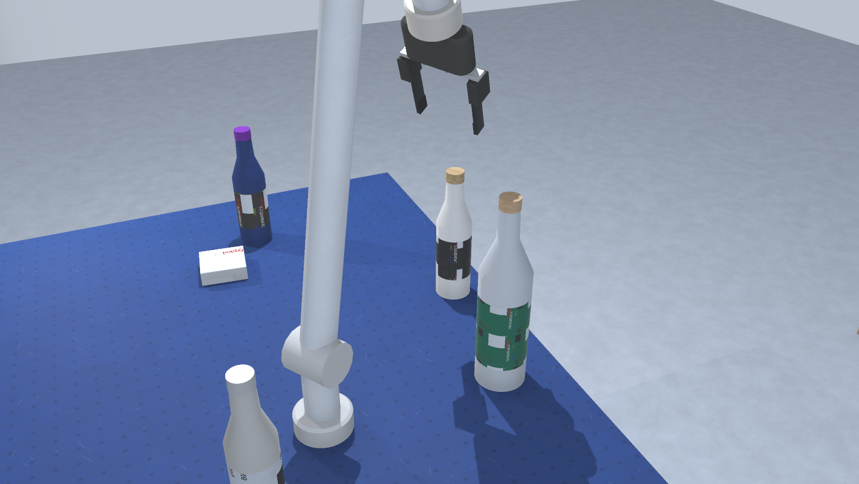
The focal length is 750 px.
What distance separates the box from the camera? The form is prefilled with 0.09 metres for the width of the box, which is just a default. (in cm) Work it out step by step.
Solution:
Physical size ~ 7.9 cm
Edges: (200, 269), (245, 262)
Size in the image = sqrt((245 - 200)**2 + (269 - 262)**2) = 46 px
Depth = focal length * physical size / size in the image = 750 * 7.9 / 46 = 128.8 cm
